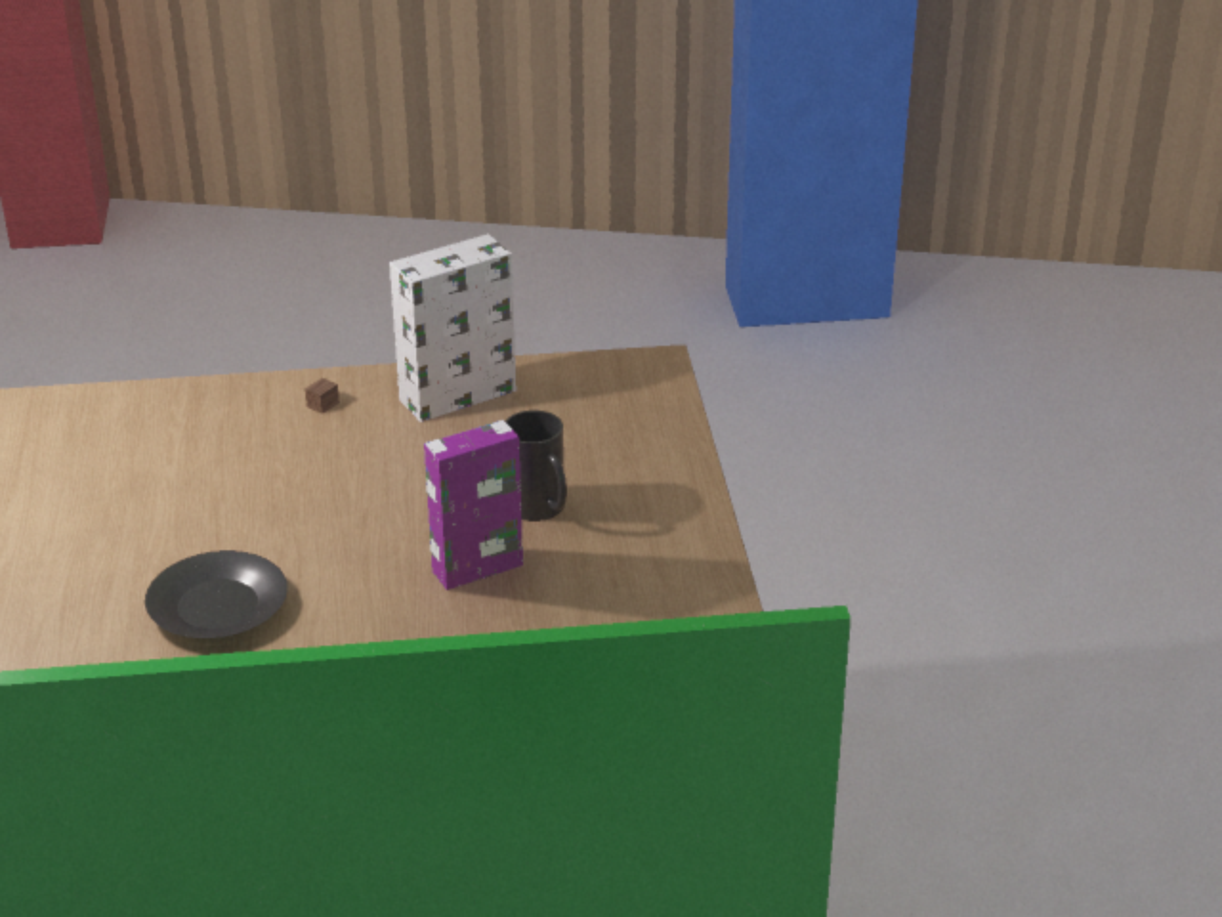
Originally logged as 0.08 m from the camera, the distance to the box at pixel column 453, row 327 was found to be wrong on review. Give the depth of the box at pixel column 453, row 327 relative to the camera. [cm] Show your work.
Actual size ≈ 15.3 cm
Endpoints: (396, 332), (512, 324)
Size in the image = √((512 - 396)² + (332 - 324)²) = 116 px
Focal length ≈ 2050 px
Depth = focal length · actual size / size in the image = 2050 · 15.3 / 116 = 270.4 cm
